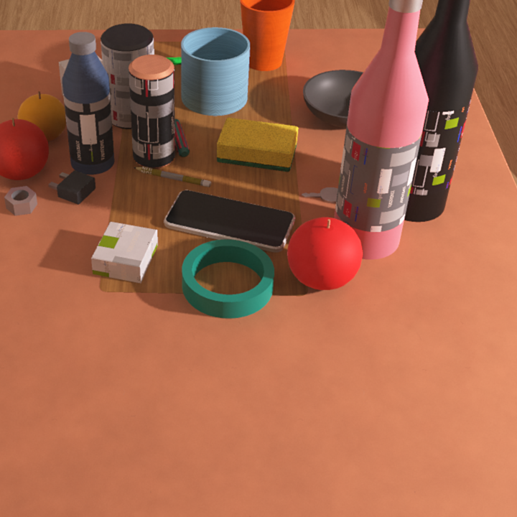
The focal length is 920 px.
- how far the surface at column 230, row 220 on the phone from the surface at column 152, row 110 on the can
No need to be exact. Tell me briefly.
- roughly 16 cm
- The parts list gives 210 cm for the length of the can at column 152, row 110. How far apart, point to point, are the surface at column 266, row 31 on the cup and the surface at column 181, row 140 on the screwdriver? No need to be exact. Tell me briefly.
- 22 cm or so.
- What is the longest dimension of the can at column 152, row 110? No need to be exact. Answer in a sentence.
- That 210 cm doesn't fit this picture. I'd estimate 14 cm.
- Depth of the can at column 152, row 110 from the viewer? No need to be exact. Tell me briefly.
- About 108 cm from the camera.
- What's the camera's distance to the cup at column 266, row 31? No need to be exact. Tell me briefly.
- 126 cm from the camera.
